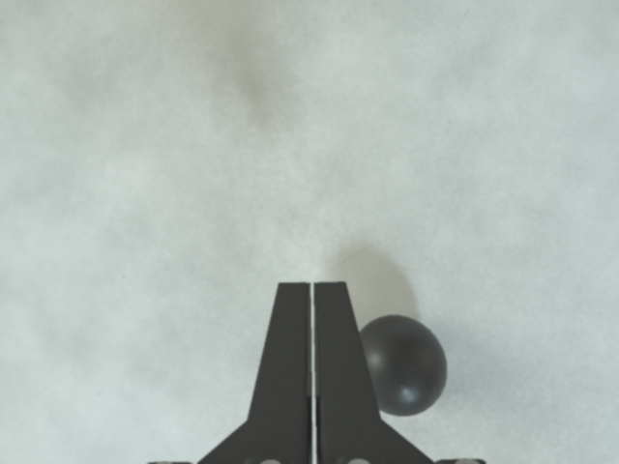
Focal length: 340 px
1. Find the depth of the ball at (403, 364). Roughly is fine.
12 centimeters
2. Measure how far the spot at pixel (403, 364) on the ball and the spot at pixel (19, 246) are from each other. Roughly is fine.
21 centimeters
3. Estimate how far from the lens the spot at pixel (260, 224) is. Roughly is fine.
17 centimeters
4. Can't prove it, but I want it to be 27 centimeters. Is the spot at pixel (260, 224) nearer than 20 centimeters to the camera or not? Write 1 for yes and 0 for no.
1
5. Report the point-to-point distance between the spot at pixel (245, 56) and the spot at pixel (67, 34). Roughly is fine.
10 centimeters
